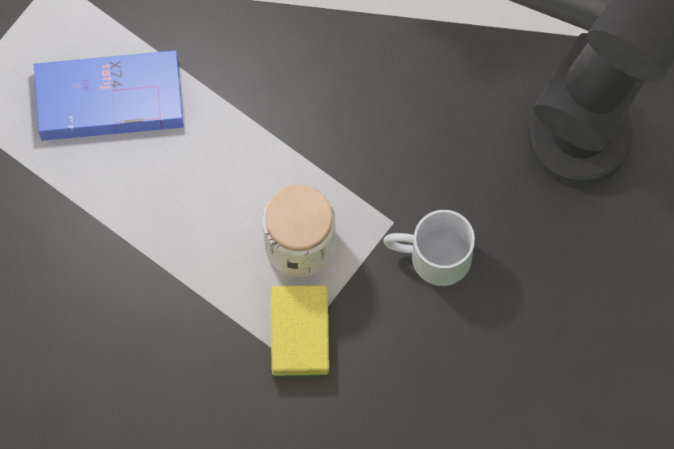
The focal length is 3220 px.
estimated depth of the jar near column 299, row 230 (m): 3.87
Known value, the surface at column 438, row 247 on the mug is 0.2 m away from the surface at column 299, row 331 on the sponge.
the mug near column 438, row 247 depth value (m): 3.83
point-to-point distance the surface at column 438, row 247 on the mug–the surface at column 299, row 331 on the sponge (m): 0.2
